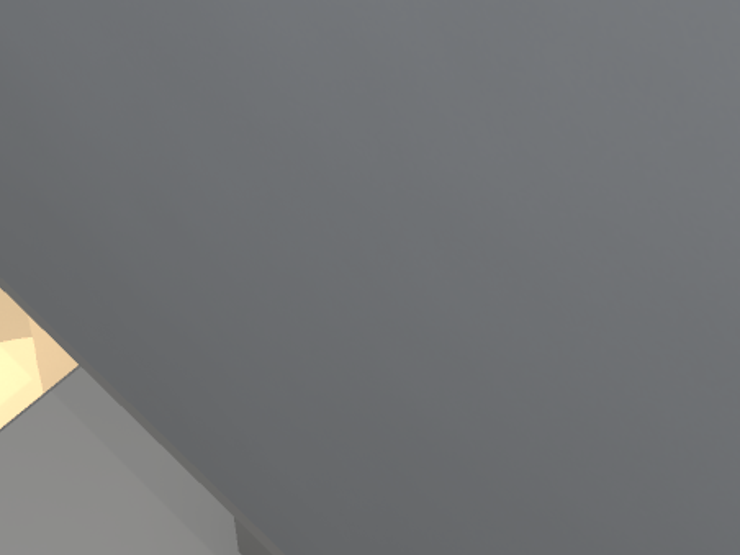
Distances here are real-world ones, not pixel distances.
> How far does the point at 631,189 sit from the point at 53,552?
31.3 cm
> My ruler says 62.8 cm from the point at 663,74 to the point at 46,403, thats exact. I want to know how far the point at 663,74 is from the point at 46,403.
62.8 cm
